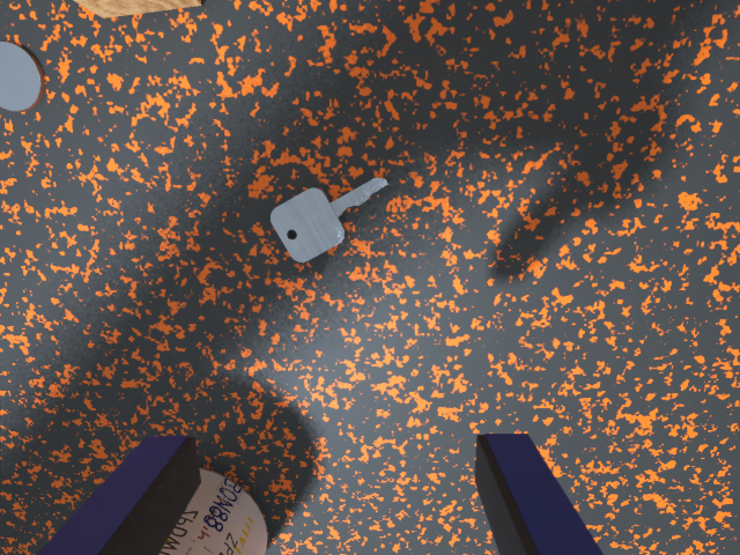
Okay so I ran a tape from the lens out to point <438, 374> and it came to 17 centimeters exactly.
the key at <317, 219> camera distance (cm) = 15.2
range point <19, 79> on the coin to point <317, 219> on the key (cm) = 12.6
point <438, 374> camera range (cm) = 17
